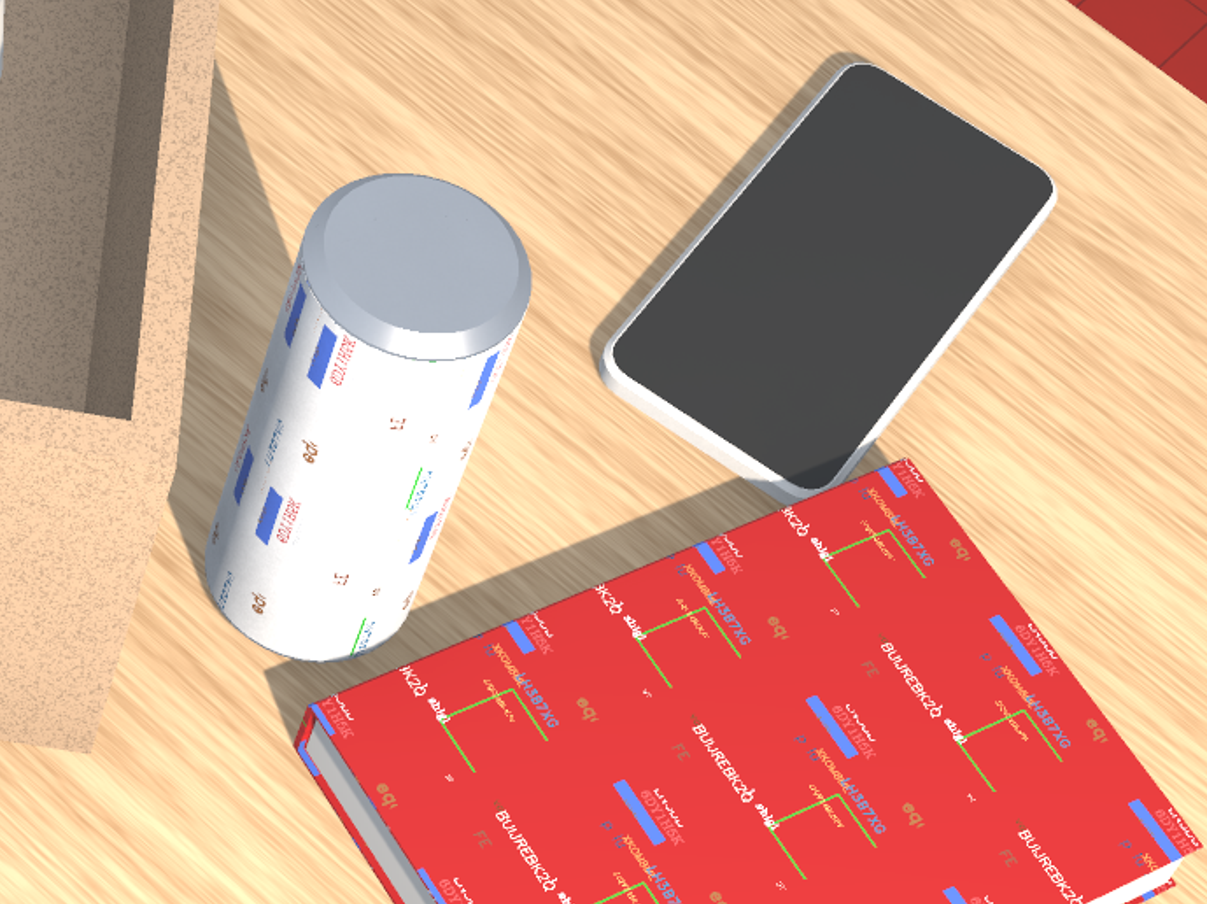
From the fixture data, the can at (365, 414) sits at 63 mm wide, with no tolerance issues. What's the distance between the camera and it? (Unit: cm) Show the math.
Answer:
Actual span ≈ 6.3 cm, as given
Edge pixels: (260, 378), (469, 458)
Span in the image = √((469 - 260)² + (458 - 378)²) = 224 px
Focal length ≈ 4340 px
Distance = focal length × actual span / span in the image = 4340 × 6.3 / 224 = 122.1 cm
